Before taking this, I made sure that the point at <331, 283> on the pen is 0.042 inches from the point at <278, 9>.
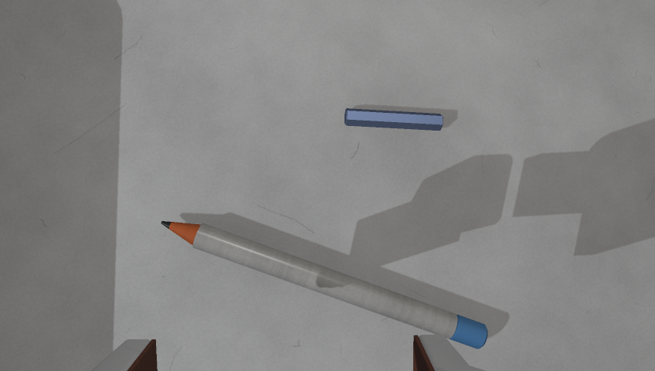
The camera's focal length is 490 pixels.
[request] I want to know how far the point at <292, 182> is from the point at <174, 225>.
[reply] 2 inches
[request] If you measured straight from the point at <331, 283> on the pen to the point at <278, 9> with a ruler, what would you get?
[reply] Roughly 4.6 inches. The 0.042 inches figure must have the wrong number or unit.
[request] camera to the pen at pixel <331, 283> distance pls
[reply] 7.5 inches
